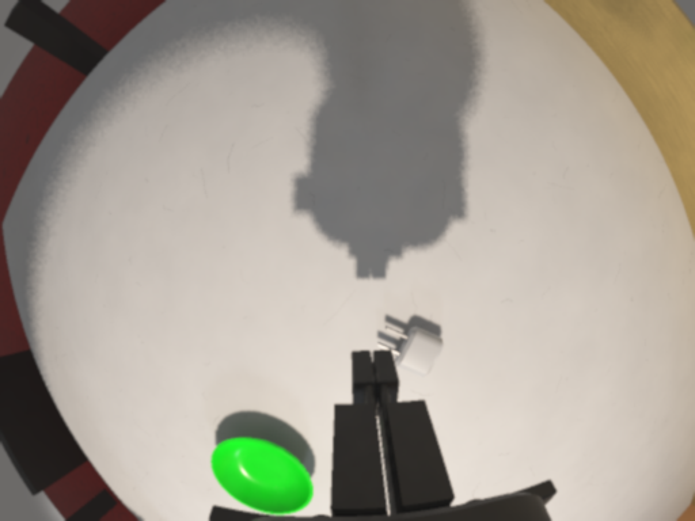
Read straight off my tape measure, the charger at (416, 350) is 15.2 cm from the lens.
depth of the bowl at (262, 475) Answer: About 16.9 cm.
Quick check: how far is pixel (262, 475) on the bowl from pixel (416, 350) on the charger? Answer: About 15.2 cm.
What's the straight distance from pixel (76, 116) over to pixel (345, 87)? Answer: About 30.7 cm.
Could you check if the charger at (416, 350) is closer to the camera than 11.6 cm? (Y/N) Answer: N.
